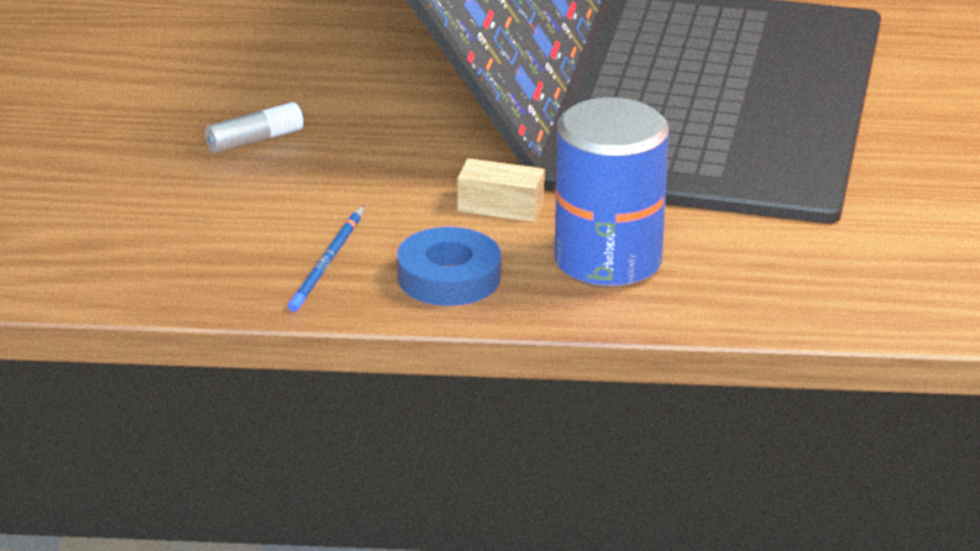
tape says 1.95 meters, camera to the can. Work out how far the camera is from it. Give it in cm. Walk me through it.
Distance ≈ 195.0 cm (your figure)
Answer: 195.0 cm
